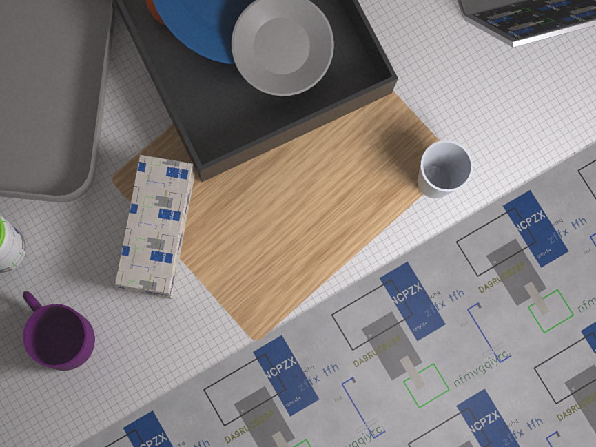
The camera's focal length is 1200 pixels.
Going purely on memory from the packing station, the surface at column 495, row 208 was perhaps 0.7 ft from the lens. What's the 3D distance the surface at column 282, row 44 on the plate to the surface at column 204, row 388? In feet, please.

~2.7 ft

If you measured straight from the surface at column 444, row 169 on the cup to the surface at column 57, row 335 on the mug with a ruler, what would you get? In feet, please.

~1.9 ft

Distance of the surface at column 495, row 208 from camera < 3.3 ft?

no

